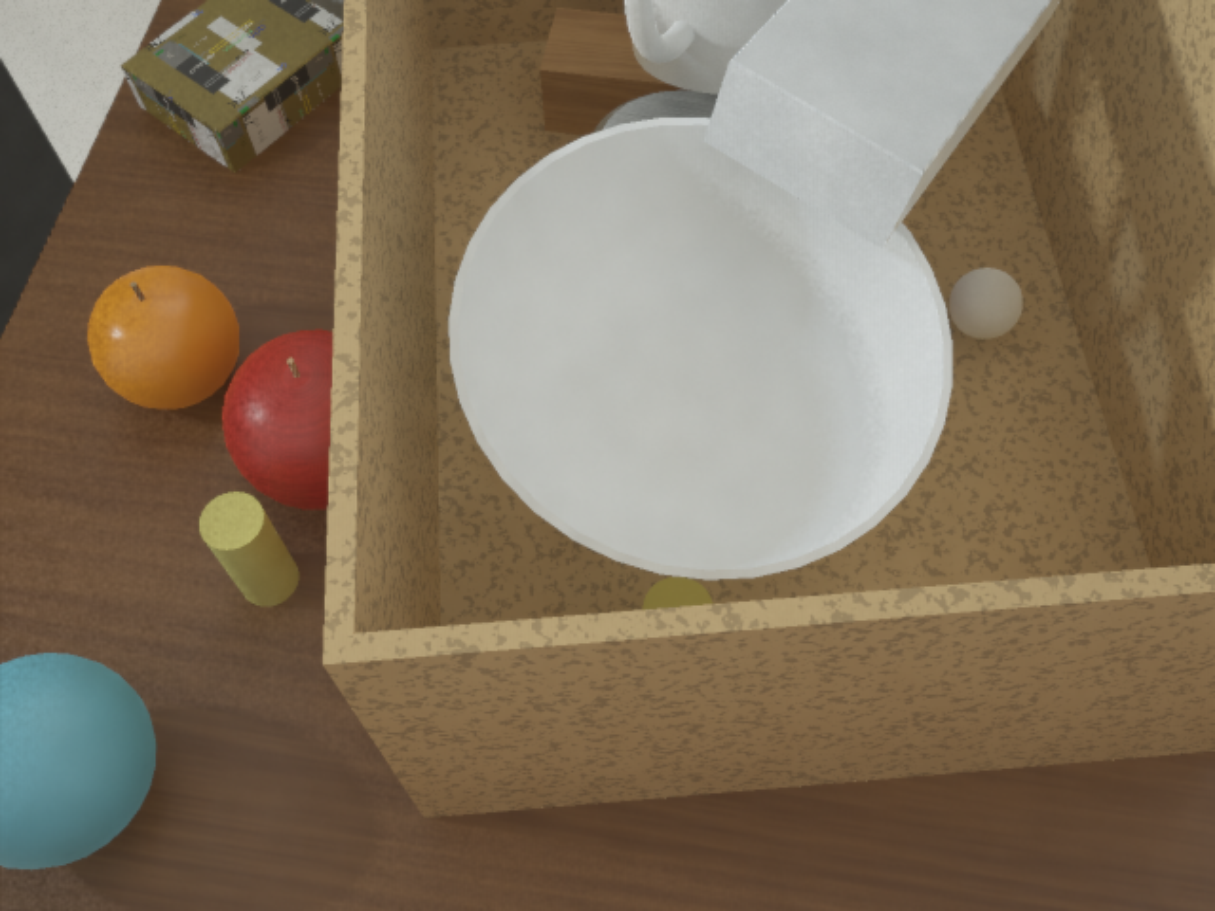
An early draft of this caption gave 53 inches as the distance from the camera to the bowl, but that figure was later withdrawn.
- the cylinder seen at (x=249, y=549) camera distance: 18.2 inches.
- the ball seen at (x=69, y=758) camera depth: 16.1 inches.
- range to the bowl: 17.2 inches.
